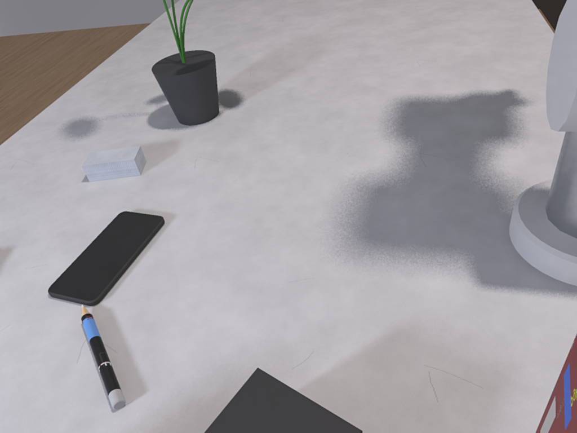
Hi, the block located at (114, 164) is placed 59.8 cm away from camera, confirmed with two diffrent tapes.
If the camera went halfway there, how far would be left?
29.9 cm
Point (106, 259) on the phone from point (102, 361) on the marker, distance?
13.1 cm
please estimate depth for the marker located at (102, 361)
37.5 cm
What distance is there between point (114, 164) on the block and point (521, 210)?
47.5 cm
